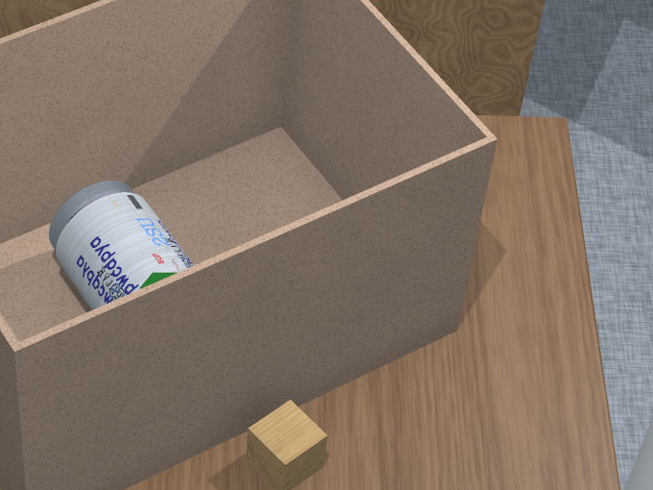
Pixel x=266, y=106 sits 162 cm from the camera.
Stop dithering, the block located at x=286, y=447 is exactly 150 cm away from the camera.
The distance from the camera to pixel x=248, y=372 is 150 cm.
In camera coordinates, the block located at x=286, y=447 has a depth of 150 cm.
